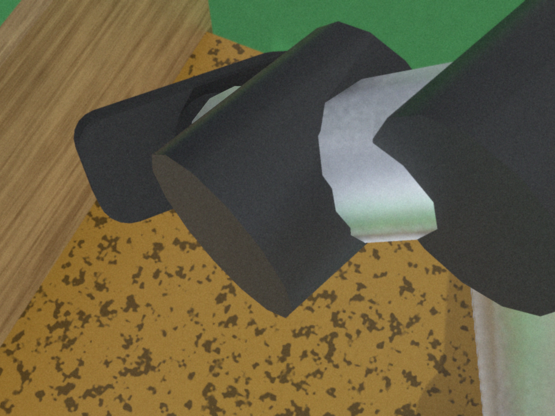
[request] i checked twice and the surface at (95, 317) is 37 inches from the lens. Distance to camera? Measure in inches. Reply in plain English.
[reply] No need to estimate: it's 37 inches.
